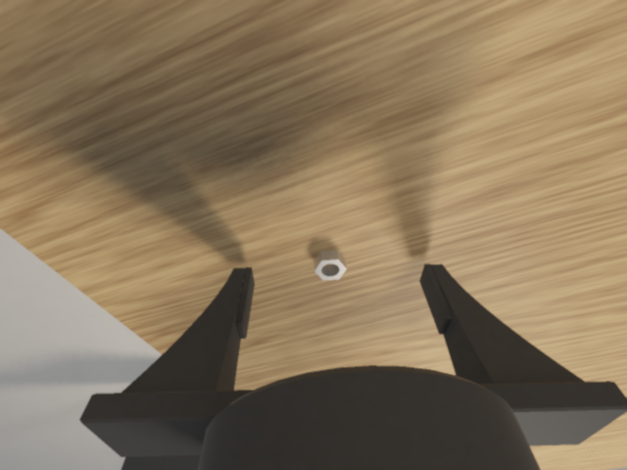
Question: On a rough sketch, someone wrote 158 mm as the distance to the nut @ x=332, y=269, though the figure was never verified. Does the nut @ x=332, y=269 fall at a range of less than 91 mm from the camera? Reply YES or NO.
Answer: NO

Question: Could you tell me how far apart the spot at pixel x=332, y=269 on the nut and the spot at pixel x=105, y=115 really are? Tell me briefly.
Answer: Roughly 80 mm in a straight line.

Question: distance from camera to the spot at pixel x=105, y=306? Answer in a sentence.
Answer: I'd estimate 127 mm.

